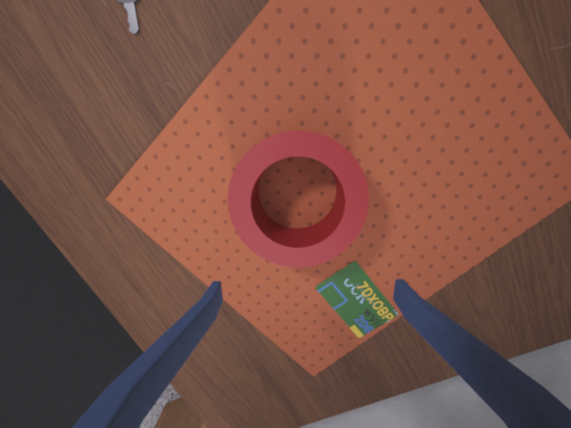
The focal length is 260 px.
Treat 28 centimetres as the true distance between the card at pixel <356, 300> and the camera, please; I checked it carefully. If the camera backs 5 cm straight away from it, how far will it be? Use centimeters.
33 cm
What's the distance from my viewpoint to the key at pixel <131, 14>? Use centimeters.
Approx. 21 cm
